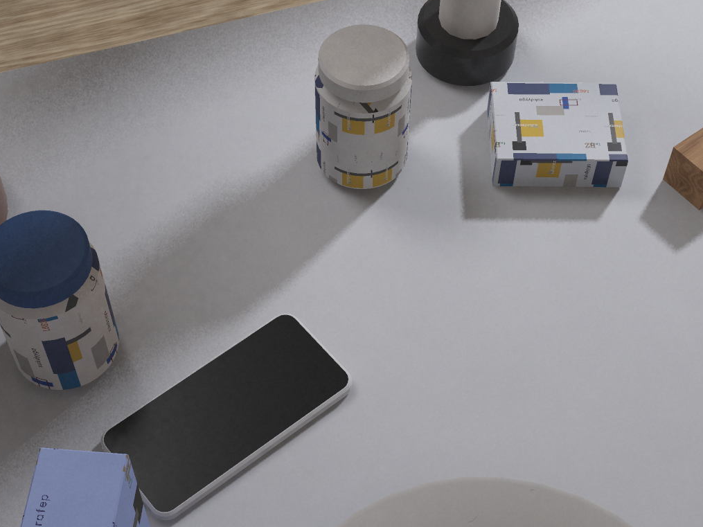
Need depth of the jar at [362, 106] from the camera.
77.6 cm
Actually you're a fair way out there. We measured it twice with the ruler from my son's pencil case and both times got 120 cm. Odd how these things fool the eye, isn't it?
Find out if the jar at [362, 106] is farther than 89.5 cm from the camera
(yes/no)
yes
